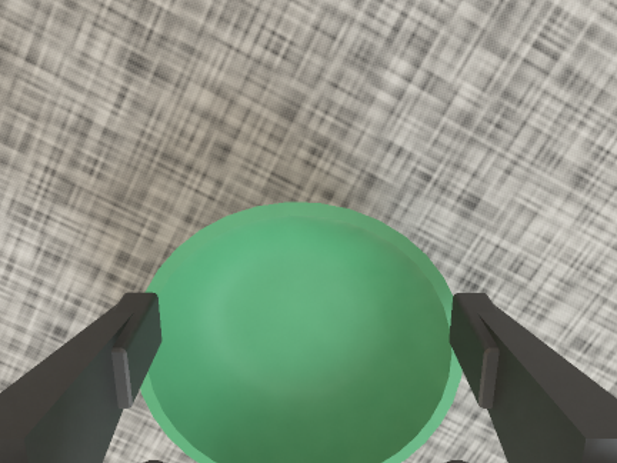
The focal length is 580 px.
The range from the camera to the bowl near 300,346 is 156 mm.
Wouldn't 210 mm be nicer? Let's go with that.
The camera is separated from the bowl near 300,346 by 156 mm.
